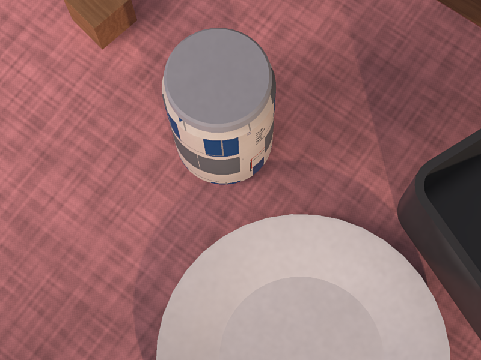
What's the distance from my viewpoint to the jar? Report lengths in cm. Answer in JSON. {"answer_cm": 58.8}
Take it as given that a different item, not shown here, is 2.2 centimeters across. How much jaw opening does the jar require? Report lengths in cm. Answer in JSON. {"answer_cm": 8}
